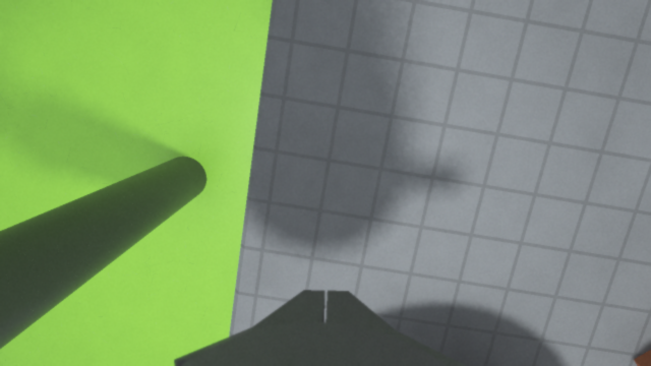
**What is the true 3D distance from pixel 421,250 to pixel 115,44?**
814 mm

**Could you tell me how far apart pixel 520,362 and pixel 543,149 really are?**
93 mm

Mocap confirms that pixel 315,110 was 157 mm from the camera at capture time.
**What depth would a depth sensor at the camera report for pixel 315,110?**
157 mm

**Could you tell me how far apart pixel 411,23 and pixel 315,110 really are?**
48 mm

